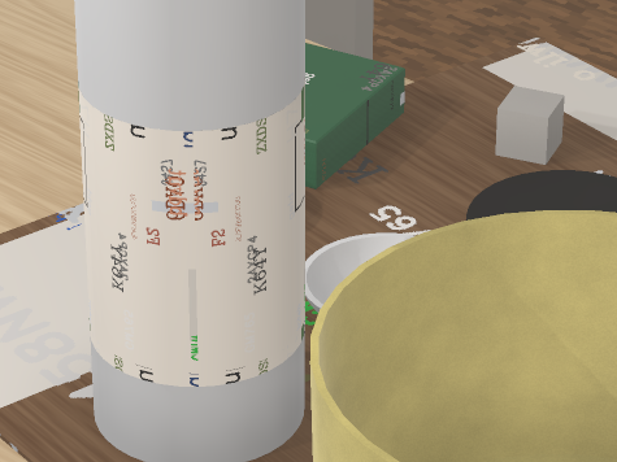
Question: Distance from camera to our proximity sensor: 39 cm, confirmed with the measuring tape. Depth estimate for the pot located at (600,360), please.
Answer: 103.7 cm

